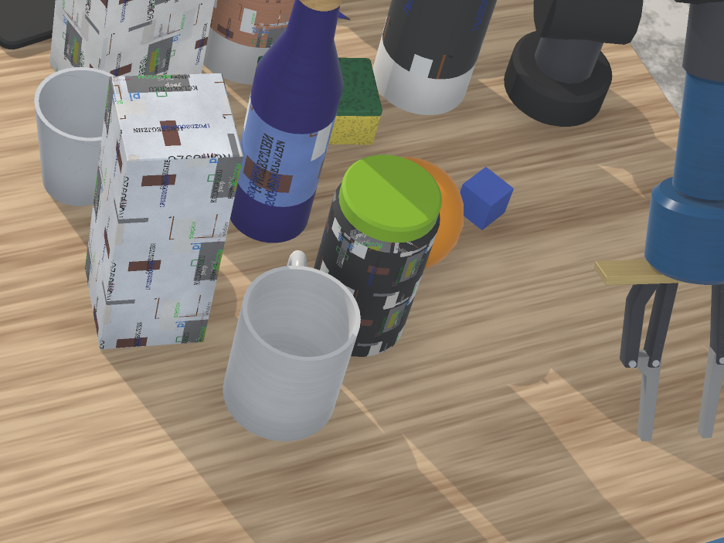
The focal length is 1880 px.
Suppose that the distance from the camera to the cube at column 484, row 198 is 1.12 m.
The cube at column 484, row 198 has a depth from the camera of 1.12 m.
